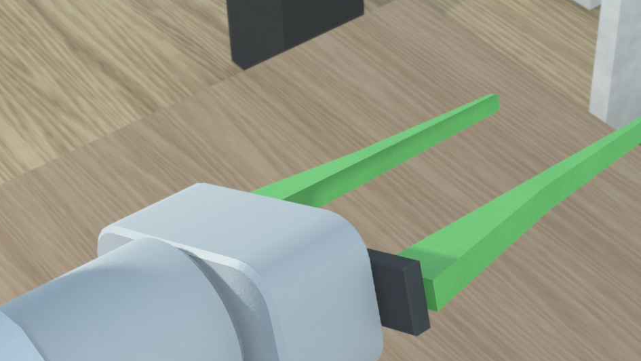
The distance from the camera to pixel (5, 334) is 11.8 in.
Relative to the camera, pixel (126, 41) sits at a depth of 91.2 in.
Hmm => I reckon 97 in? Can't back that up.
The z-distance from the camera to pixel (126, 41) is 91.2 in.
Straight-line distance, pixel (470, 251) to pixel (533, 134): 19.6 in.
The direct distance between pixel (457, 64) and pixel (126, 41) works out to 58.4 in.
